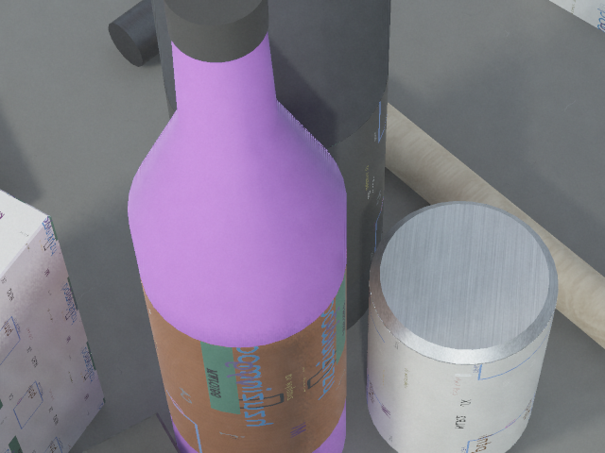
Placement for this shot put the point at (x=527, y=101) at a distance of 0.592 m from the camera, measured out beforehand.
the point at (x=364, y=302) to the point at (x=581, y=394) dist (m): 0.078
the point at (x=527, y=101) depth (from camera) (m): 0.592
